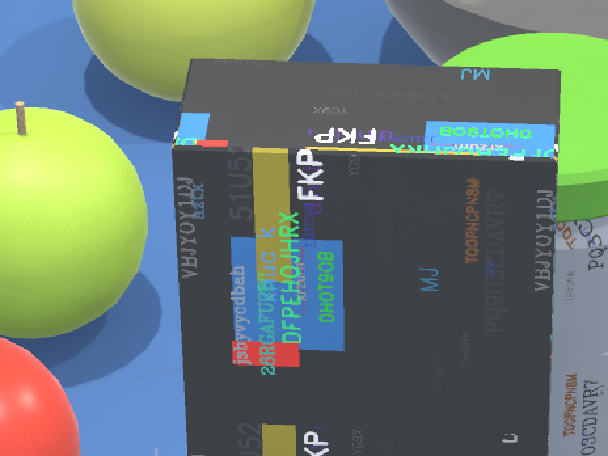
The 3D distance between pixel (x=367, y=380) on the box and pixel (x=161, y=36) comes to 27.9 cm.
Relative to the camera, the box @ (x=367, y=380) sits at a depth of 79.6 cm.
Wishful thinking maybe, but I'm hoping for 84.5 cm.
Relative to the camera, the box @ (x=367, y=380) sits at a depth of 79.6 cm.
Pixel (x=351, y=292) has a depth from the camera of 78.1 cm.
